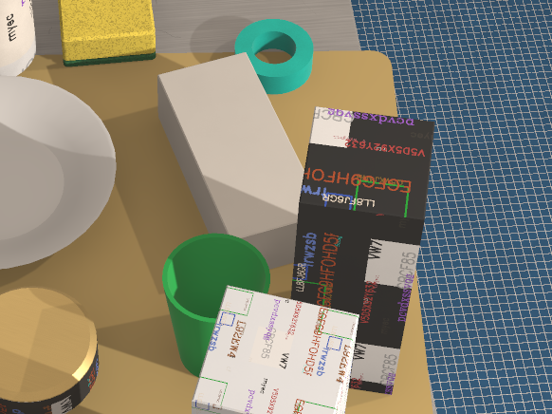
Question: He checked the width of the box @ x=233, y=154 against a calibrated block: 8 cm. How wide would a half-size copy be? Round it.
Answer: 4 cm

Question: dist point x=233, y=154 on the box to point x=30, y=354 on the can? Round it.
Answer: 21 cm

